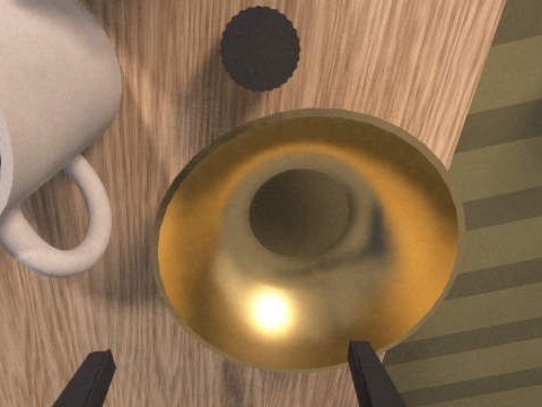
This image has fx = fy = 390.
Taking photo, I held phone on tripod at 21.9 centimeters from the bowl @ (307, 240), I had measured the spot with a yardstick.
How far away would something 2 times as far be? That would be 43.8 centimeters.
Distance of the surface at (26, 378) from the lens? Measured from the camera, the surface at (26, 378) is 26.3 centimeters away.
